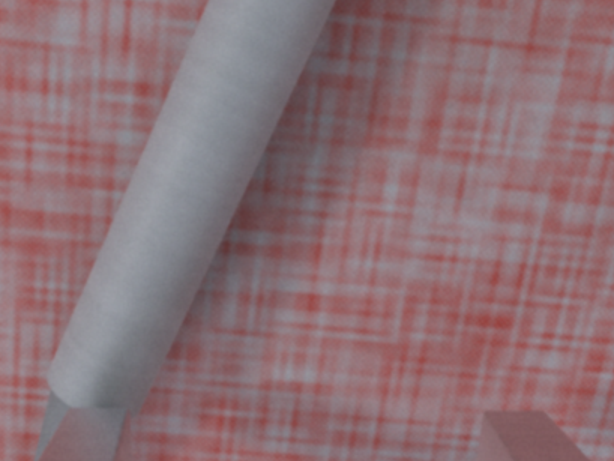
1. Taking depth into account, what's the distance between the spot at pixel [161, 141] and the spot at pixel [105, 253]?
Roughly 0.017 m.
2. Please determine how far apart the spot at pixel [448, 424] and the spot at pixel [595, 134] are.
Roughly 0.051 m.
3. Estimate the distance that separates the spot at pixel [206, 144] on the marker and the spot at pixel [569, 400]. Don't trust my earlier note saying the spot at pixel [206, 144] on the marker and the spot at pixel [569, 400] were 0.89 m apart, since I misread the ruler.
Roughly 0.076 m.
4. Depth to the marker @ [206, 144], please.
Roughly 0.089 m.
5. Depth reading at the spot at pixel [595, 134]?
Roughly 0.111 m.
